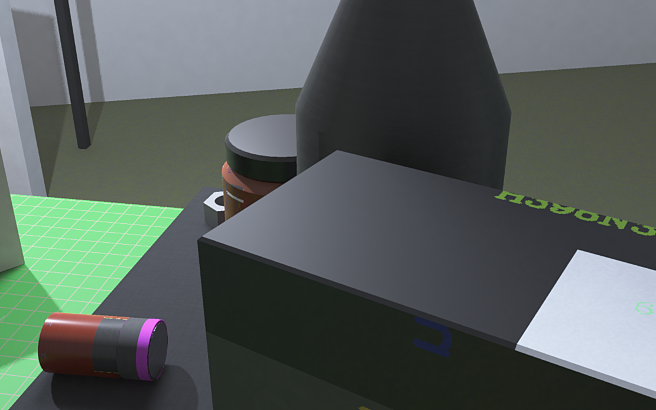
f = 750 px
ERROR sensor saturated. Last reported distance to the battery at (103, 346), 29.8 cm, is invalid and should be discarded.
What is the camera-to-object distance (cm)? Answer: 40 cm
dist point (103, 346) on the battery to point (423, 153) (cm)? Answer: 24.1 cm
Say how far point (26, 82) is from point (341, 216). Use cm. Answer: 358.9 cm
